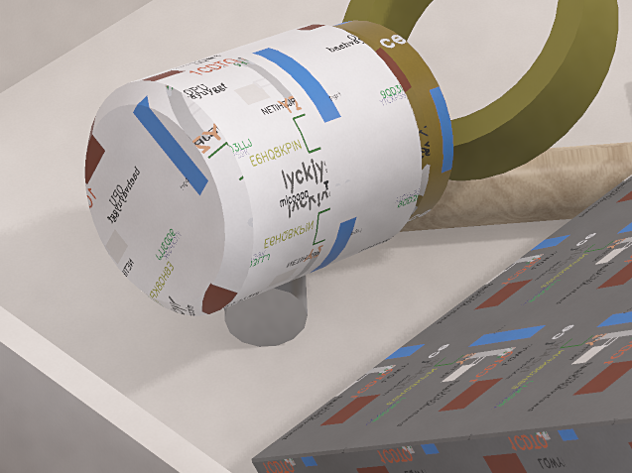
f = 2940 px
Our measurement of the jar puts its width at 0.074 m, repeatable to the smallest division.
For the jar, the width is 0.074 m.
